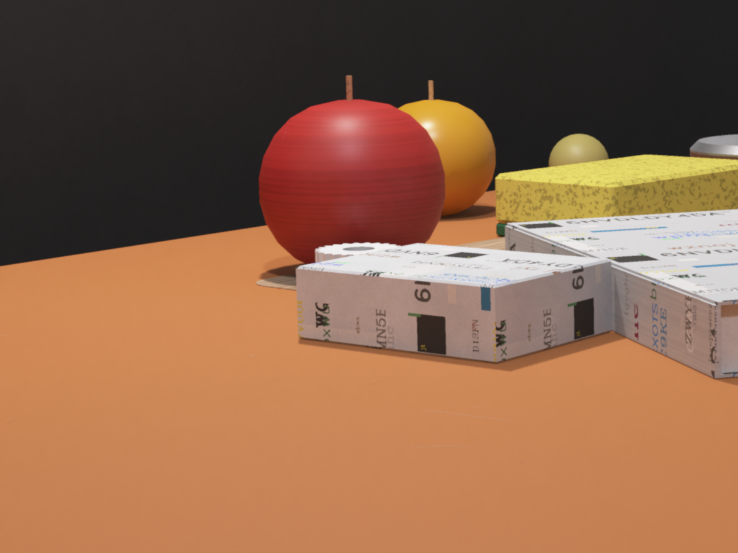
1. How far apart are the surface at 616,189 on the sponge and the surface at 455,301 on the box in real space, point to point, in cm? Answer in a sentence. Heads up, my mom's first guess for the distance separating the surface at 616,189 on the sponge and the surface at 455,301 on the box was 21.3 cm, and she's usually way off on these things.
In the real scene, the surface at 616,189 on the sponge and the surface at 455,301 on the box are separated by 26.1 cm, point to point.
